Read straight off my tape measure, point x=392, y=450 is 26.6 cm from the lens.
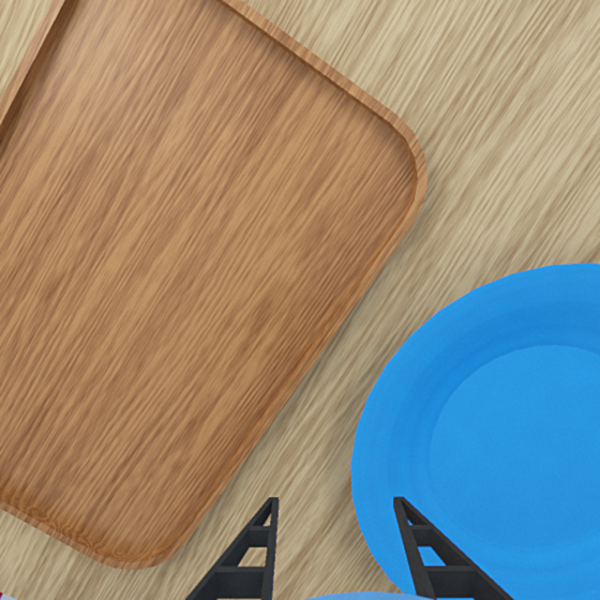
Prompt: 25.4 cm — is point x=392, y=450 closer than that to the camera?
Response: no

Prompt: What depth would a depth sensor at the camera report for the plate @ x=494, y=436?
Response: 27.5 cm

